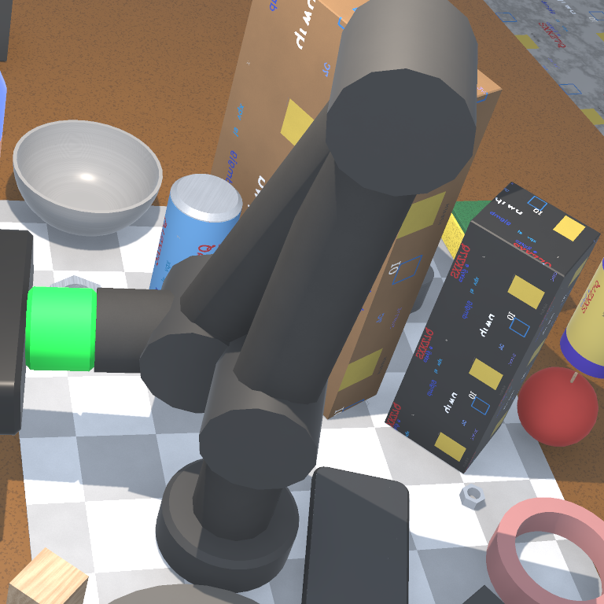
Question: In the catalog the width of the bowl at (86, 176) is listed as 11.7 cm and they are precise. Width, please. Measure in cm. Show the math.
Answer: True size = 11.7 cm (given)
No estimate is needed, so the answer is 11.7 cm.
